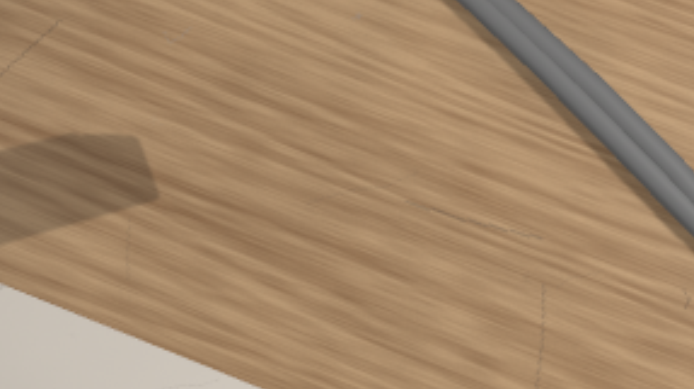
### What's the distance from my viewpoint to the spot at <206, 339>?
approx. 10.3in

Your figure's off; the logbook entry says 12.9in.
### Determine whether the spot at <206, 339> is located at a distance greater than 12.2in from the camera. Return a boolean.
true

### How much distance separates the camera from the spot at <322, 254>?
approx. 12.6in

